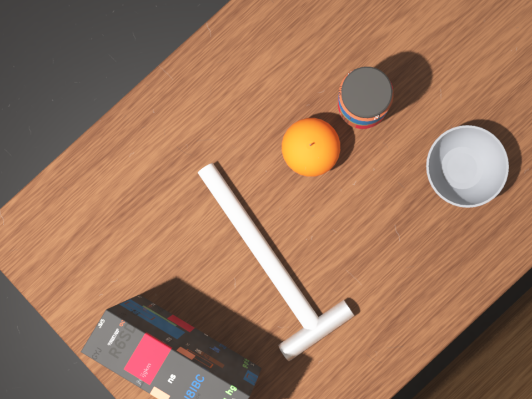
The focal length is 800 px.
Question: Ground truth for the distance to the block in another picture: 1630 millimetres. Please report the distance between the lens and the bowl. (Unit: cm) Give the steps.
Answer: Physical size ≈ 11.1 cm
Endpoints: (438, 195), (496, 137)
Size in the image = sqrt((496 - 438)^2 + (195 - 137)^2) = 82 px
Depth = focal length * physical size / size in the image = 800 * 11.1 / 82 = 108.3 cm
